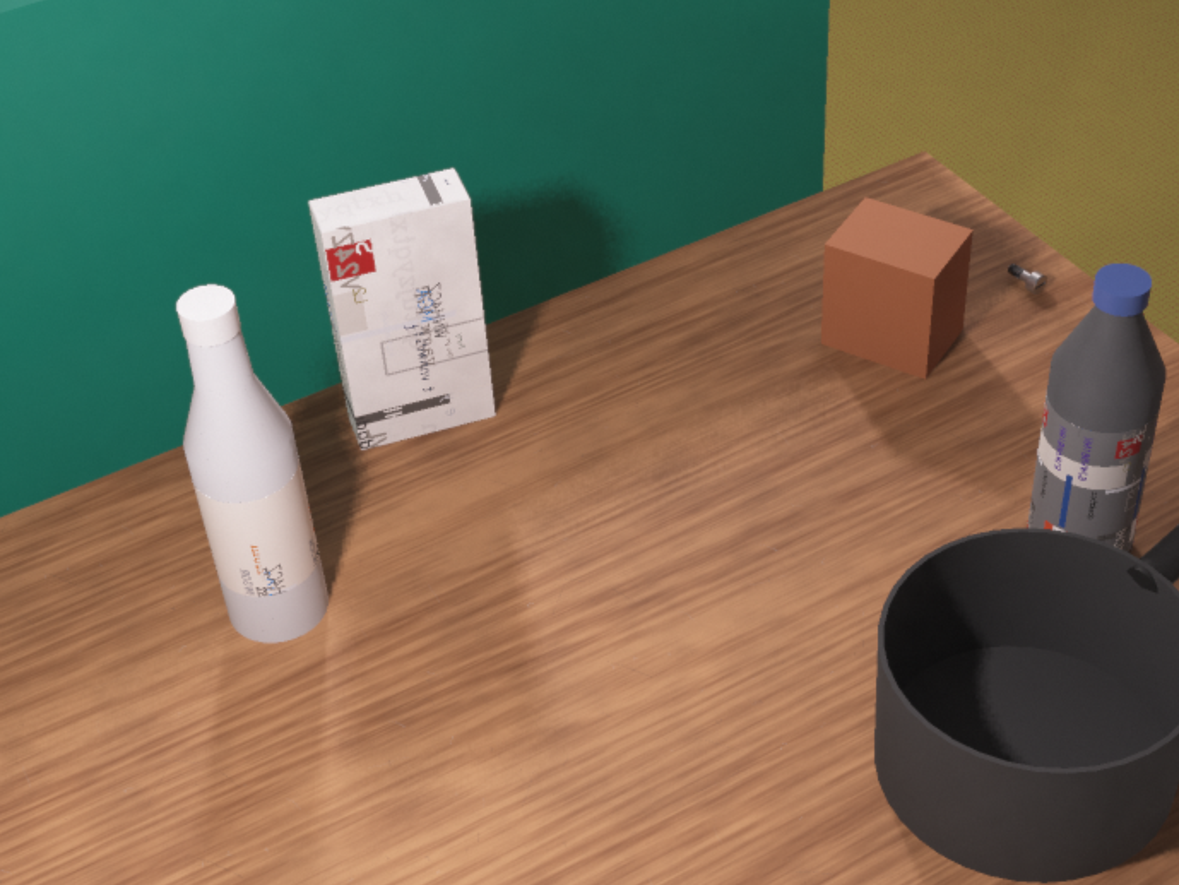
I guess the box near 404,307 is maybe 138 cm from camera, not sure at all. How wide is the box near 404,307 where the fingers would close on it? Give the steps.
Distance ≈ 120.6 cm
Edges: (332, 323), (479, 296)
Apparent size = √((479 - 332)² + (323 - 296)²) = 149 px
Focal length ≈ 1940 px
True size = distance × apparent size / focal length = 120.6 × 149 / 1940 = 9.3 cm
